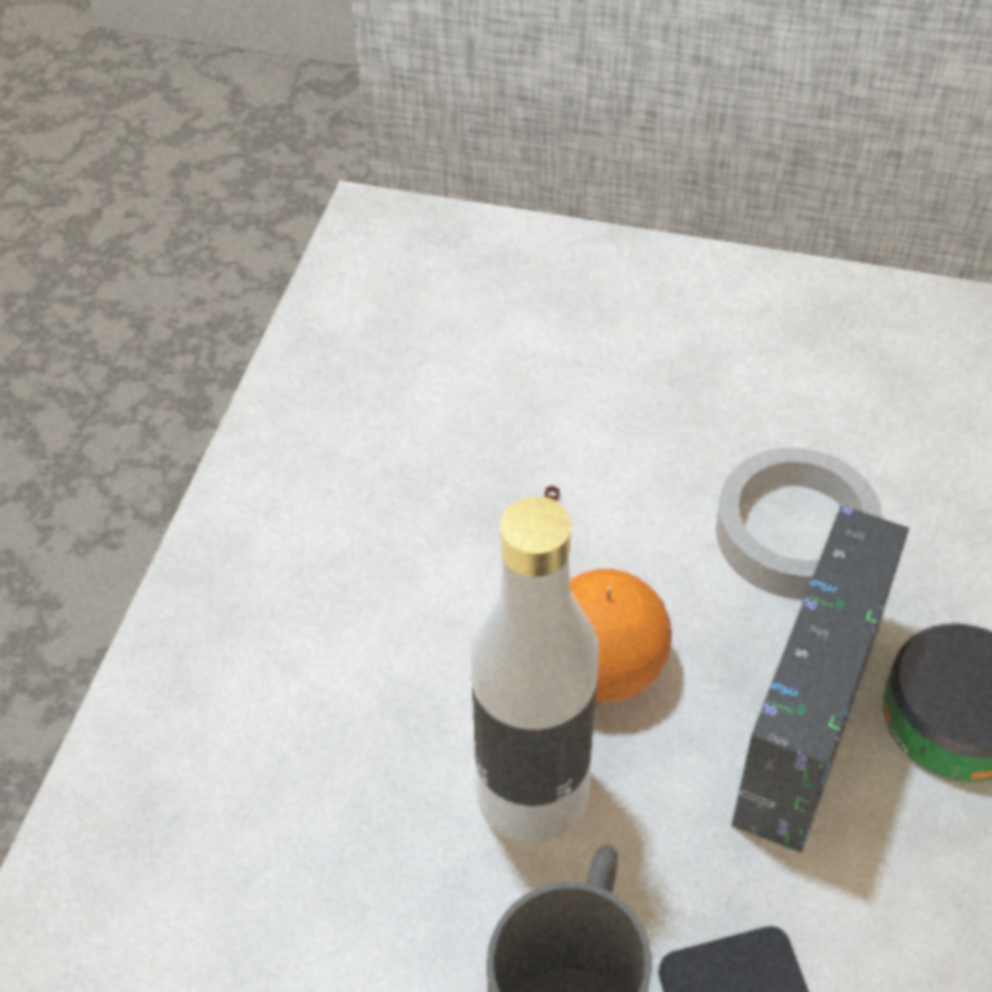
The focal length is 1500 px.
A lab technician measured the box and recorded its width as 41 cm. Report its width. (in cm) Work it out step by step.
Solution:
41 cm can't be right, so I'll go by the picture.
Depth ≈ 74.7 cm
Edge pixels: (779, 664), (857, 691)
Apparent size = √((857 − 779)² + (691 − 664)²) = 83 px
Actual size = depth × apparent size / focal length = 74.7 × 83 / 1500 = 4.1 cm
